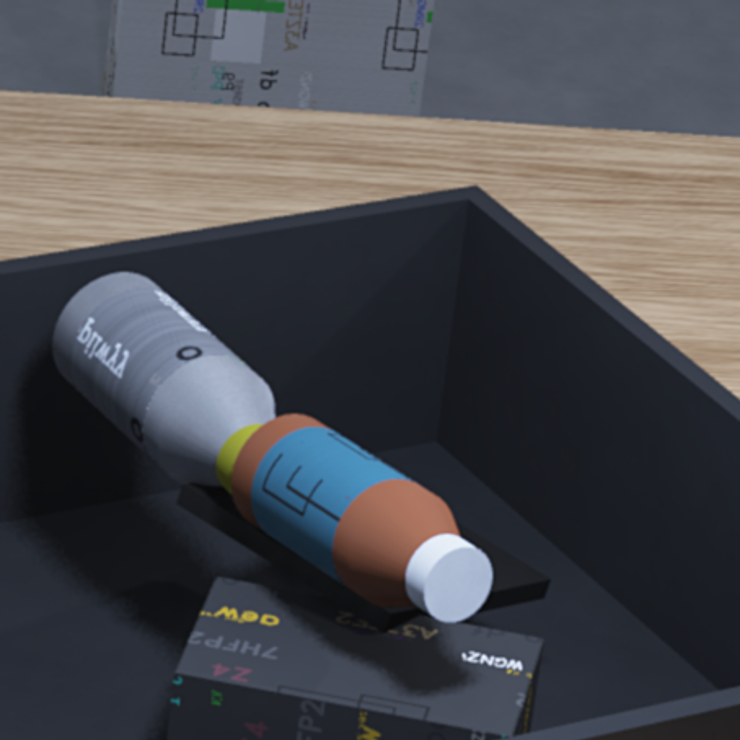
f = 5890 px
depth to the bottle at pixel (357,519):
221cm
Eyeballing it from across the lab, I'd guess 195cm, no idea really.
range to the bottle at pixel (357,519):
221cm
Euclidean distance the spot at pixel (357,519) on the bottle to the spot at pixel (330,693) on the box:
7cm
